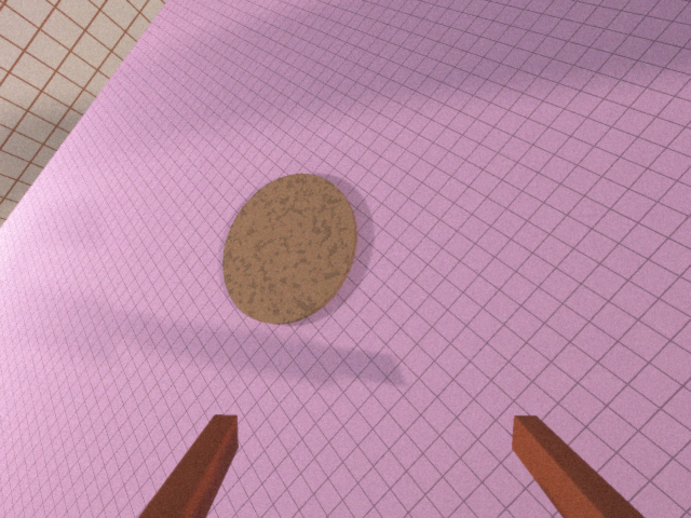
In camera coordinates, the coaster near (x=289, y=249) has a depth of 18.2 cm.
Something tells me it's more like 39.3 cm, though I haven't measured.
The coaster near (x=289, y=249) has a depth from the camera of 18.2 cm.
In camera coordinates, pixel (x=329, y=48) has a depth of 21.9 cm.
